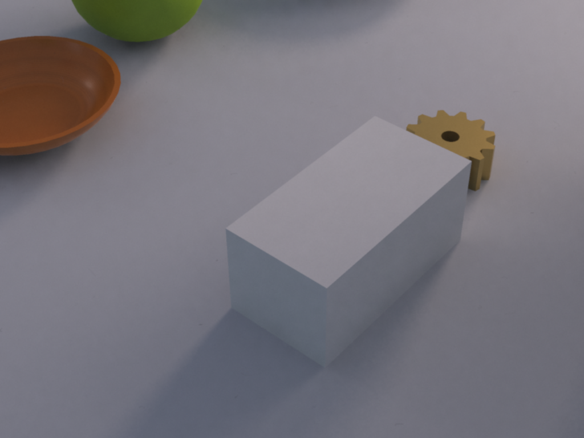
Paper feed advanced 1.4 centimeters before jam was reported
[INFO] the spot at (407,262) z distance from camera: 38.7 centimeters
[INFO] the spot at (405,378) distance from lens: 36.5 centimeters
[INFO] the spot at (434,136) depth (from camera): 44.6 centimeters
